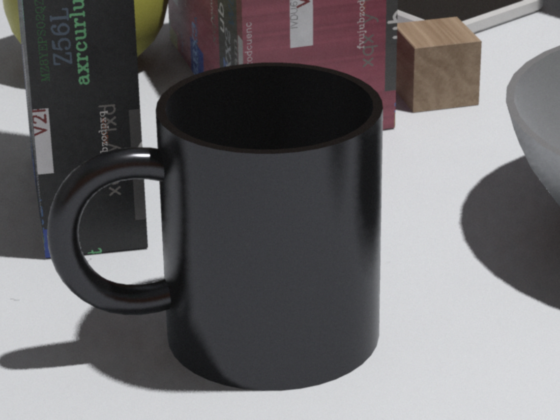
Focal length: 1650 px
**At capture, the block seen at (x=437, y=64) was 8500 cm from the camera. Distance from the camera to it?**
It looks closer to 70.2 cm, so I'd double-check that 8500 cm.

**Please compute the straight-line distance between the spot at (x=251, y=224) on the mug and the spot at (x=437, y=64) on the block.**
Close to 23.2 cm.

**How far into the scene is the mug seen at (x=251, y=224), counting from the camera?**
49.3 cm or so.

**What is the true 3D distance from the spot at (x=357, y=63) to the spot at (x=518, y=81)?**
Around 8.9 cm, point to point.

